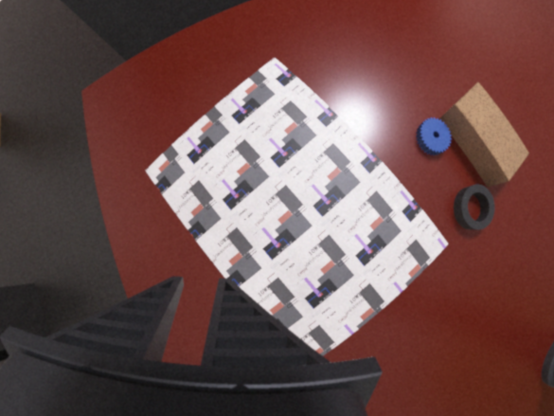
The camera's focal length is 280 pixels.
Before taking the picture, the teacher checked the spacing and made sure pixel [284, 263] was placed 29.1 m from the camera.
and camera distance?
It looks closer to 29.1 centimetres, so I'd double-check that 29.1 m.
